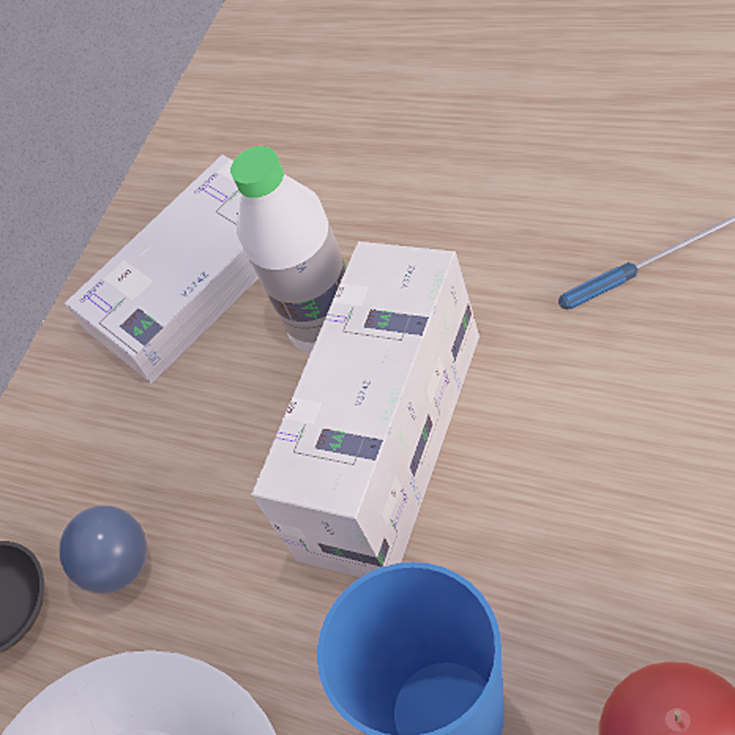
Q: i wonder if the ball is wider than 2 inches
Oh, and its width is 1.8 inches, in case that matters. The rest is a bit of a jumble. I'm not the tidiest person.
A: No.
